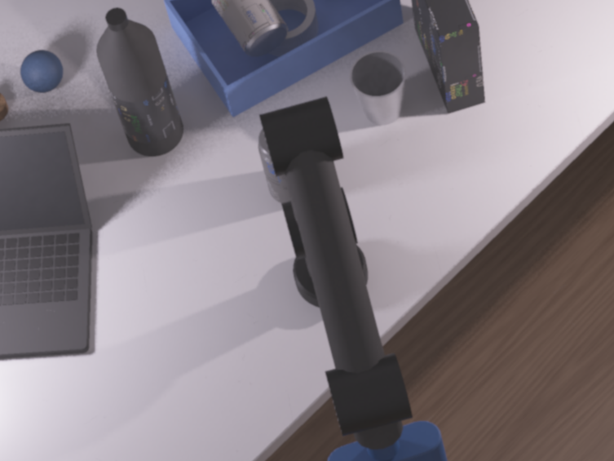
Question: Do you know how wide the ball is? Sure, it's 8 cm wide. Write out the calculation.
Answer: True span = 8.0 cm (given)
Answer: 8.0 cm
